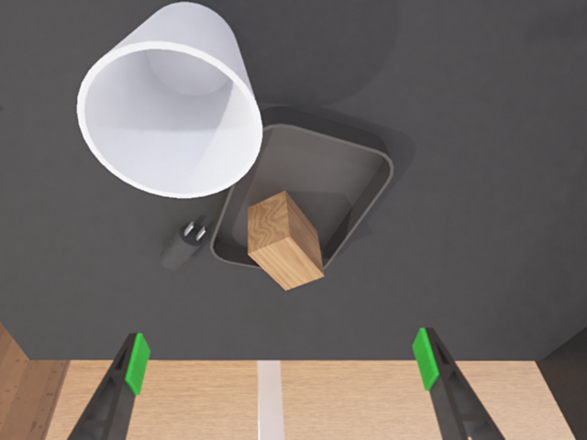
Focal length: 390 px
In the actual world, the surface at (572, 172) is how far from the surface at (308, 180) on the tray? approx. 24.6 cm
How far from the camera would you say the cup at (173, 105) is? approx. 27.1 cm
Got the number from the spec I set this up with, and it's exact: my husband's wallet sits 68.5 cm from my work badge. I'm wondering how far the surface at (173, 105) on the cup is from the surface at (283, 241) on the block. approx. 13.5 cm
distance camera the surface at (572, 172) approx. 37.8 cm
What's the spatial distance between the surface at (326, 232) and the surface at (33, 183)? approx. 27.5 cm
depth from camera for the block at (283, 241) approx. 32.5 cm
